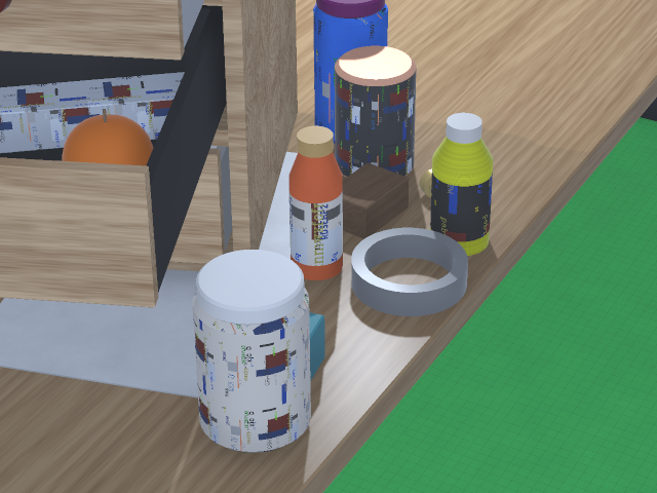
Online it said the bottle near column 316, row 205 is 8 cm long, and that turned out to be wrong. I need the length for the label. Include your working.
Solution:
Depth ≈ 143.6 cm
Edge pixels: (315, 126), (315, 279)
Apparent span = 279 − 126 = 153 px
Focal length ≈ 1720 px
Actual span = depth × apparent span / focal length = 143.6 × 153 / 1720 = 12.8 cm
